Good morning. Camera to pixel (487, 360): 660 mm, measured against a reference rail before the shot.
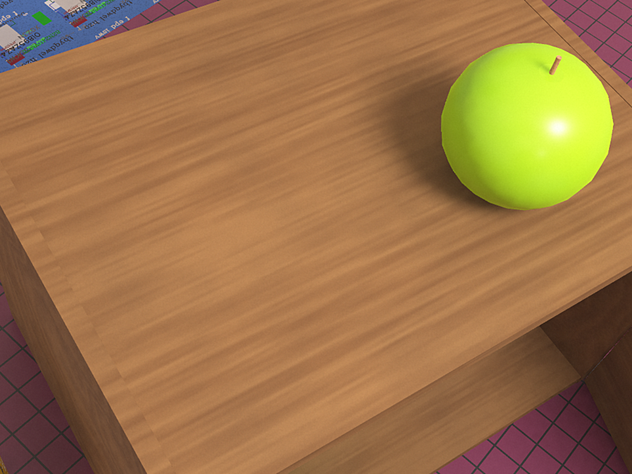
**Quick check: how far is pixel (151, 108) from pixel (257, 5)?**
The 3D distance between pixel (151, 108) and pixel (257, 5) comes to 100 mm.

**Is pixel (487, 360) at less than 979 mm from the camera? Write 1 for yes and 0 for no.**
1

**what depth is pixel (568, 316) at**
The depth at pixel (568, 316) is 646 mm.

